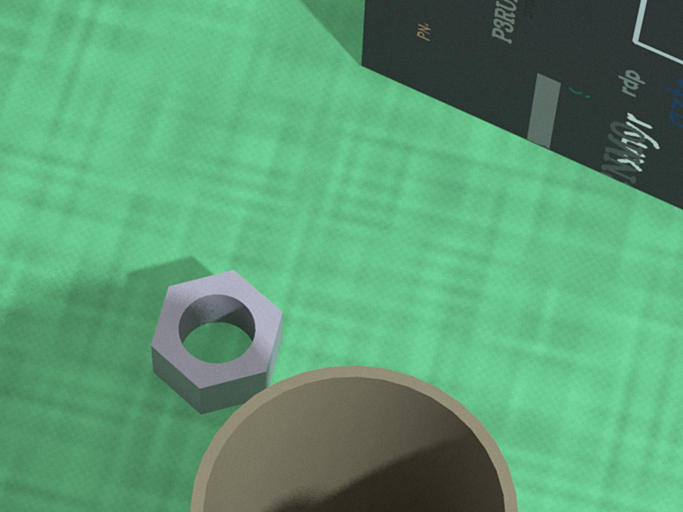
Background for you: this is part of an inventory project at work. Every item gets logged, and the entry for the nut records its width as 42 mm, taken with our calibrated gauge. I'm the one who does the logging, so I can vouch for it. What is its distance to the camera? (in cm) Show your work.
Physical size = 4.2 cm (from the question)
Endpoints: (157, 325), (275, 358)
Size in pixels = √((275 - 157)² + (358 - 325)²) = 123 px
Focal length ≈ 2850 px
Depth = focal length · physical size / size in pixels = 2850 · 4.2 / 123 = 97.3 cm
